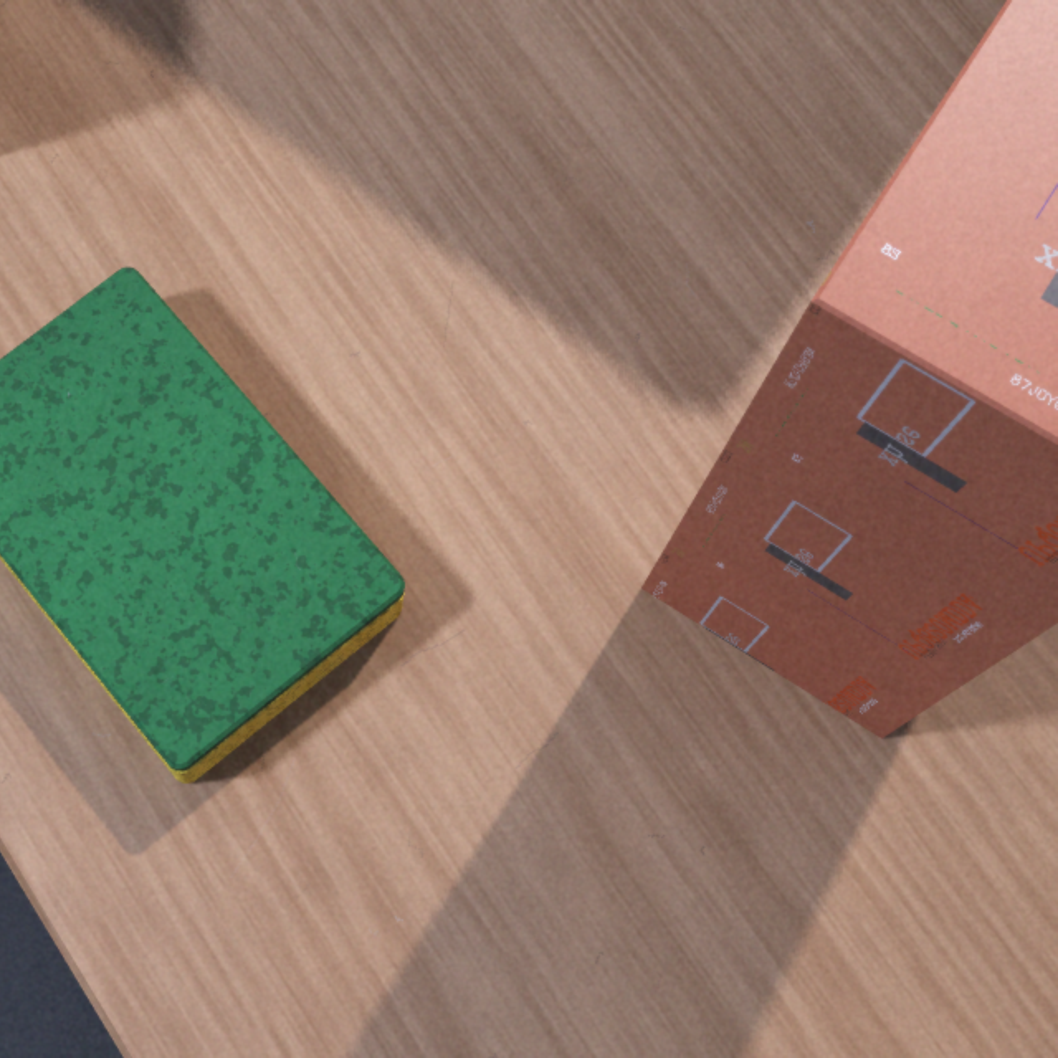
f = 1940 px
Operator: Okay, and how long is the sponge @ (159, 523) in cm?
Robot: 11.5 centimetres
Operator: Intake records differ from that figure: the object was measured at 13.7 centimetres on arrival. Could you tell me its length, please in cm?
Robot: 13.7 centimetres
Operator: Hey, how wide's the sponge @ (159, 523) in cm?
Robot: 8.7 centimetres
